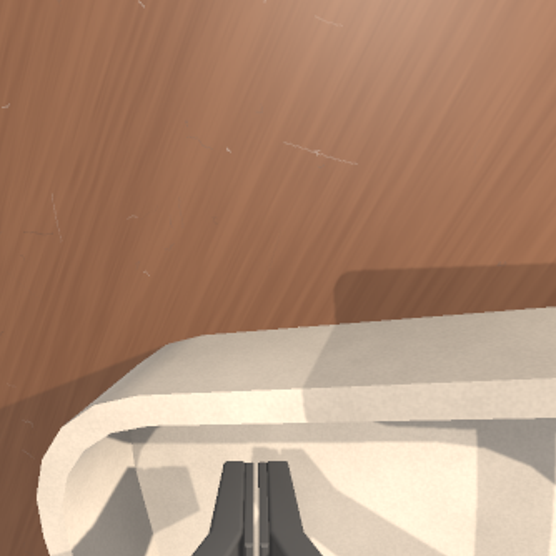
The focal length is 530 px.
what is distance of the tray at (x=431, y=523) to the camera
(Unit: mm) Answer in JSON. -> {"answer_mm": 131}
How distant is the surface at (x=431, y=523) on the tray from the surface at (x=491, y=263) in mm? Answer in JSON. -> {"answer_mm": 67}
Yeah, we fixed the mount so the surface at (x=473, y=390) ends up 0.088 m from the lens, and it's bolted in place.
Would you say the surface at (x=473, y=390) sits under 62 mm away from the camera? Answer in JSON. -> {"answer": false}
